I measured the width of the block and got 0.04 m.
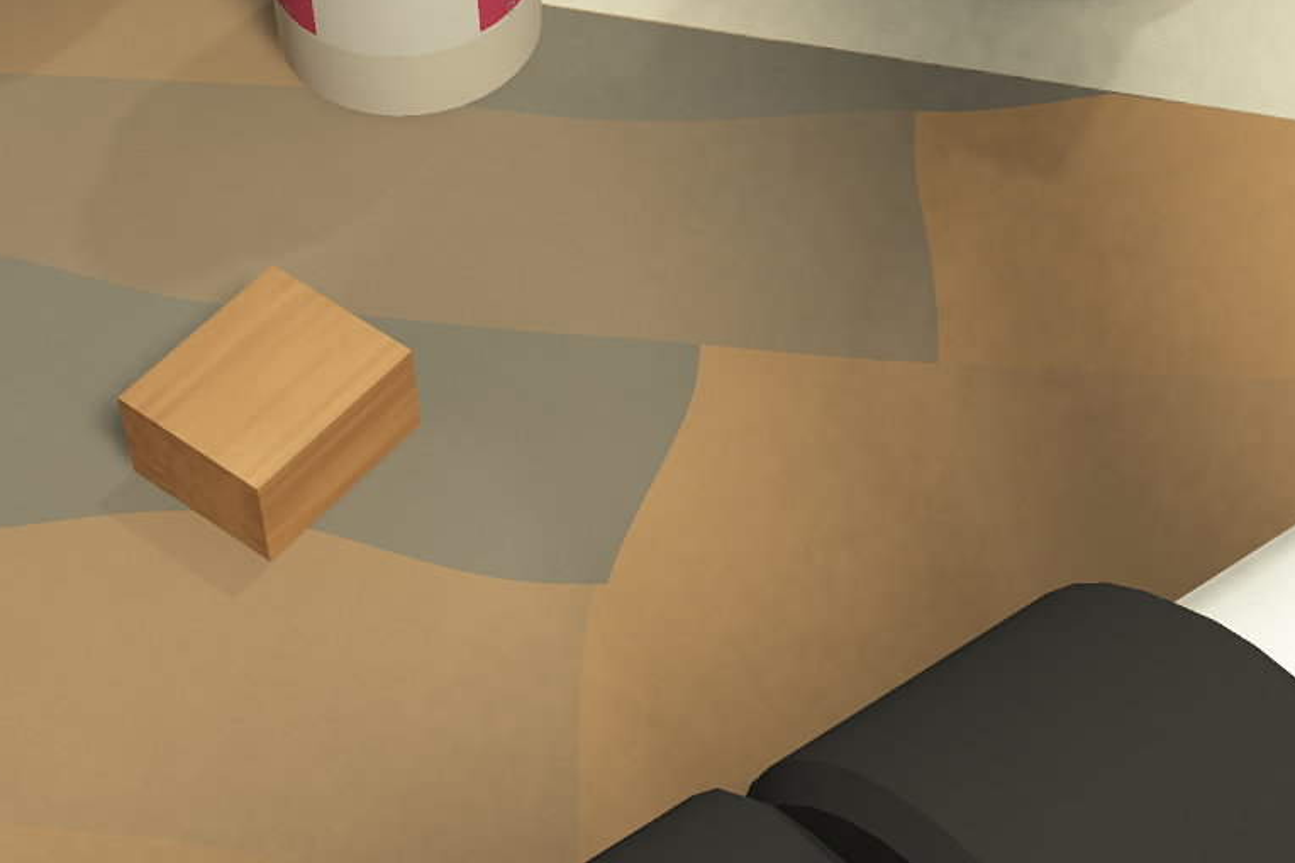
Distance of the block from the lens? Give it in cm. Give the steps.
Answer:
True size: about 4.0 cm, as given
Endpoints: (175, 497), (365, 322)
Size in pixels = sqrt((365 - 175)^2 + (497 - 322)^2) = 258 px
Focal length: about 3460 px
Distance from the camera = focal length * true size / size in pixels = 3460 * 4.0 / 258 = 53.6 cm
